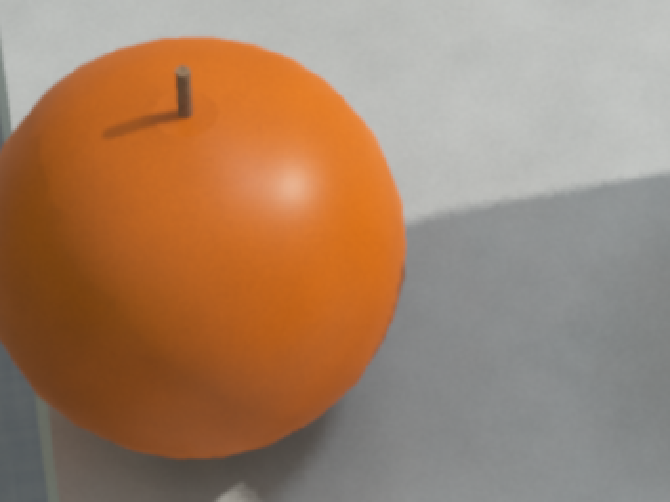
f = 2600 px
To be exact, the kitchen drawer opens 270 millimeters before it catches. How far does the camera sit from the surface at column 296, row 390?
approx. 436 millimeters
